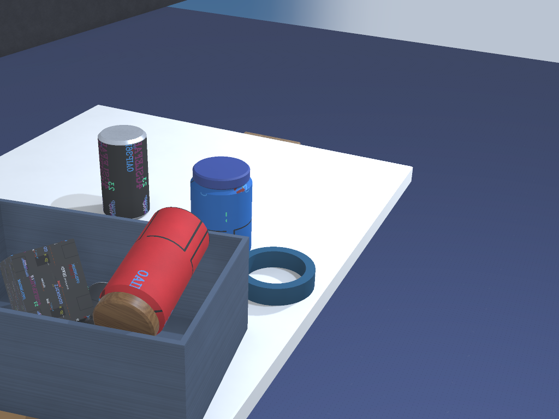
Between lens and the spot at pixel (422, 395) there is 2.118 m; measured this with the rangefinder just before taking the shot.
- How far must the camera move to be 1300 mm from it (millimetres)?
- 818 mm
